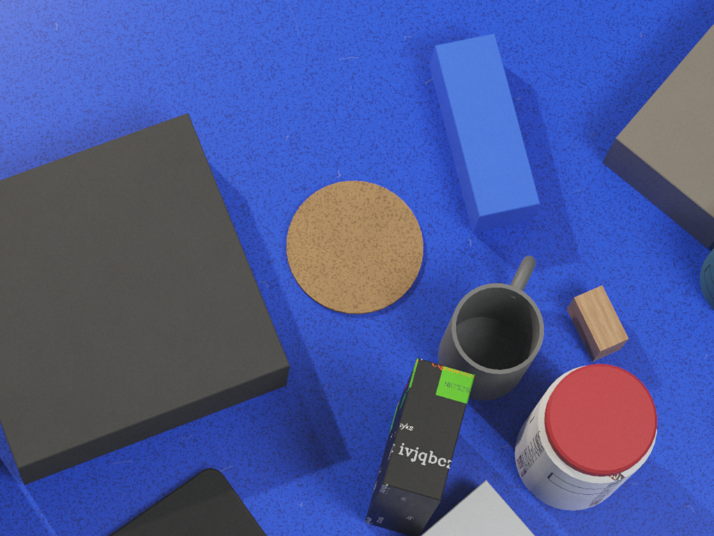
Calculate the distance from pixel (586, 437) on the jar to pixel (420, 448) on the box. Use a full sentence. The direct distance between pixel (586, 437) on the jar and pixel (420, 448) on the box works out to 0.12 meters.
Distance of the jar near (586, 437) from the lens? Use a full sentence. Along the camera's viewing axis, the jar near (586, 437) is 1.6 meters out.
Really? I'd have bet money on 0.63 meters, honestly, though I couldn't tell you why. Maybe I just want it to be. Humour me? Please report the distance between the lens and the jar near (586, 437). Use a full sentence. The camera sees the jar near (586, 437) at a depth of 1.6 meters.
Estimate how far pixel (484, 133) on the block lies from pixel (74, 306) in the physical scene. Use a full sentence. The Euclidean distance from pixel (484, 133) on the block to pixel (74, 306) measures 0.33 meters.
